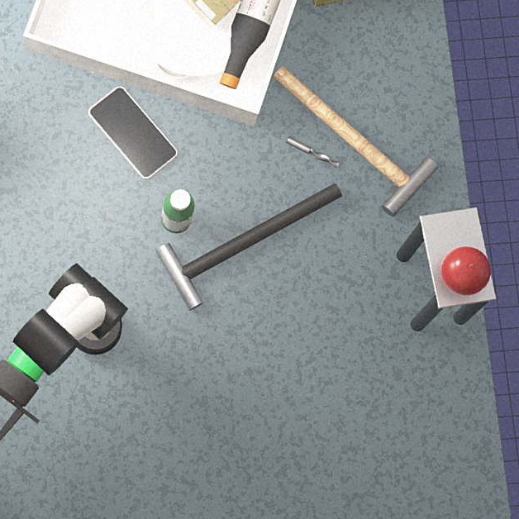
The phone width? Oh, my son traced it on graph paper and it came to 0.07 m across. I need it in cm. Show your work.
Physical size ≈ 7.0 cm (from the question)
So the width is 7.0 cm.
